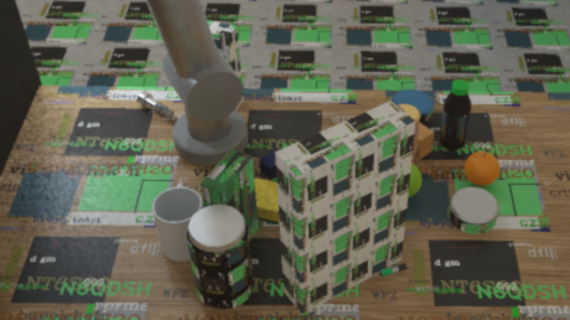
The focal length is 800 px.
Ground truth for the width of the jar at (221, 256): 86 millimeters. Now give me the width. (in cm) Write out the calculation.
Actual size ≈ 8.6 cm (from the question)
There's nothing to calculate: the width is 8.6 cm.
